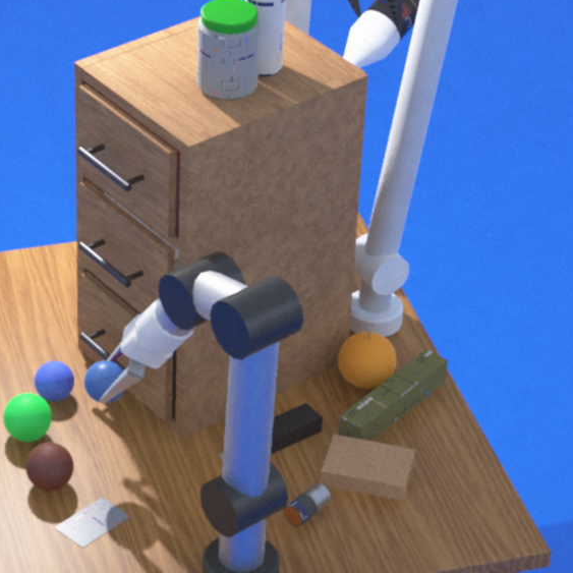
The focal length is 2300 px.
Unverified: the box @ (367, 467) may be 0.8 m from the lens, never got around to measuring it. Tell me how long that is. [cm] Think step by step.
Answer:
Depth ~ 311.6 cm
Endpoints: (325, 459), (409, 475)
Size in the image = sqrt((409 - 325)**2 + (475 - 459)**2) = 86 px
Physical size = depth * size in the image / focal length = 311.6 * 86 / 2300 = 11.7 cm
